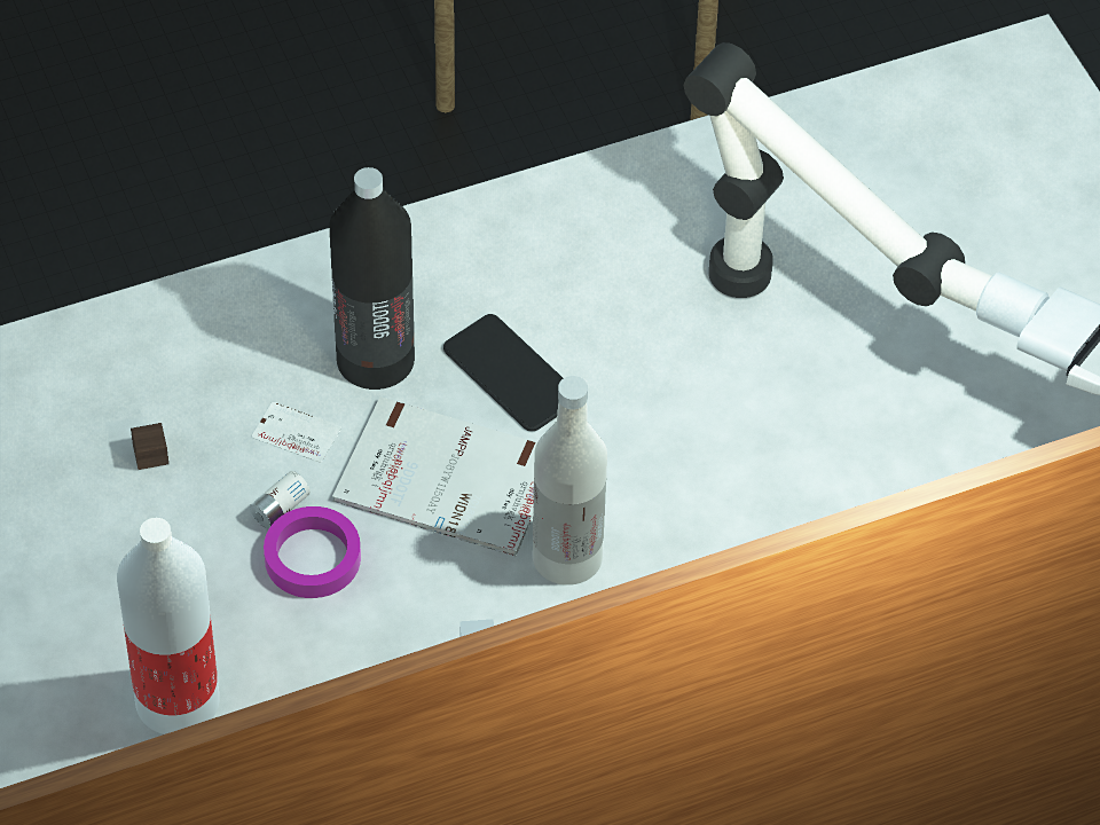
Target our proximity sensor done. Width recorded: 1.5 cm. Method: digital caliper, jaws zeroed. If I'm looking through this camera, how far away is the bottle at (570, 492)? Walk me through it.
Real size ≈ 7.4 cm
Opposite edges: (535, 479), (606, 481)
Size in the image = √((606 - 535)² + (481 - 479)²) = 71 px
Focal length ≈ 3510 px
Distance = focal length · real size / size in the image = 3510 · 7.4 / 71 = 365.8 cm
